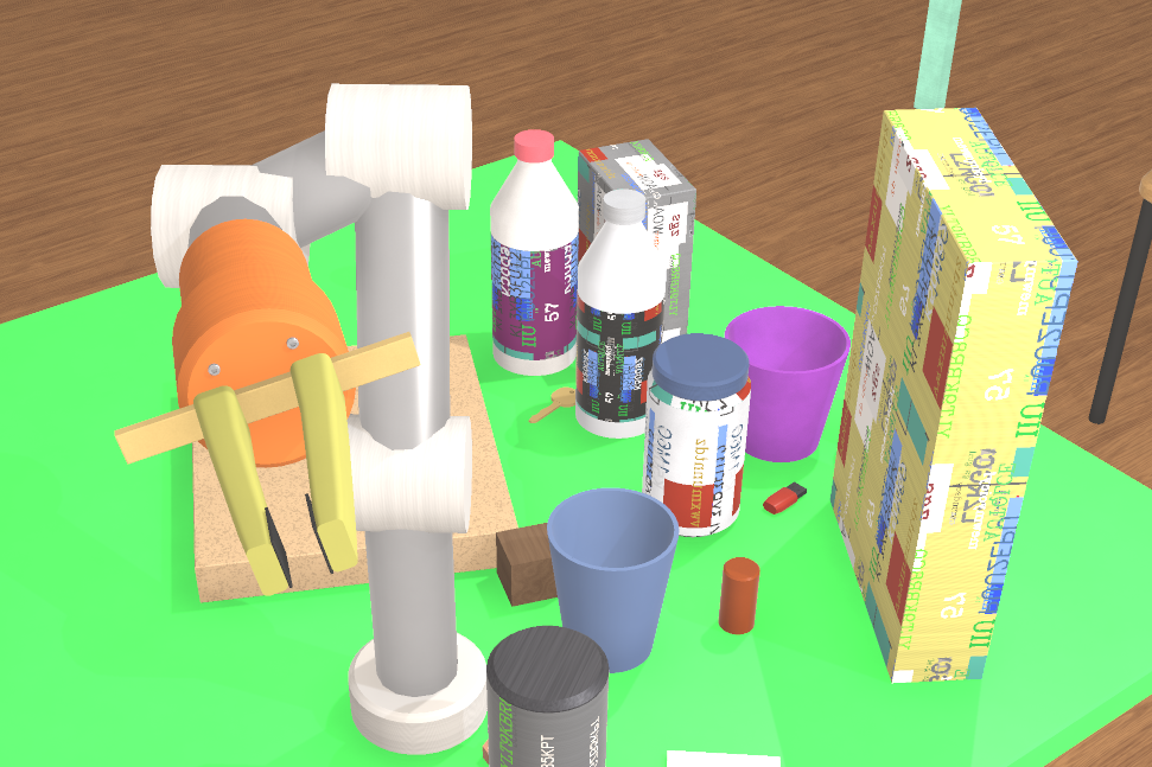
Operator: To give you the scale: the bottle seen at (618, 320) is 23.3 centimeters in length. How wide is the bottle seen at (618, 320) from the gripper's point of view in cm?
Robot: 7.6 centimeters
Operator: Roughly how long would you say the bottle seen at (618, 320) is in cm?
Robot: 23.3 centimeters
